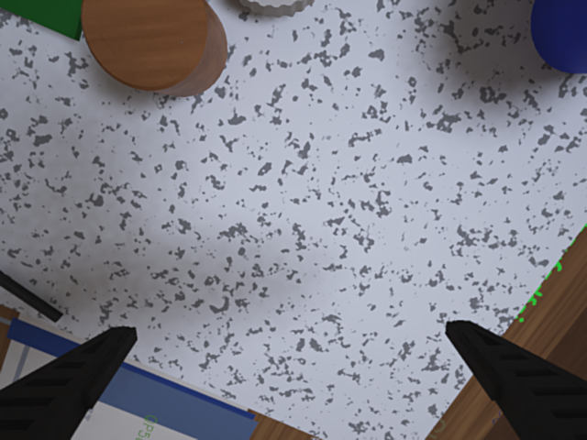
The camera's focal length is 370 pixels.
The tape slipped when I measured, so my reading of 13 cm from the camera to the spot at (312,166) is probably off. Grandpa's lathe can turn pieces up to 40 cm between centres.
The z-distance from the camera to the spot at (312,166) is 20 cm.
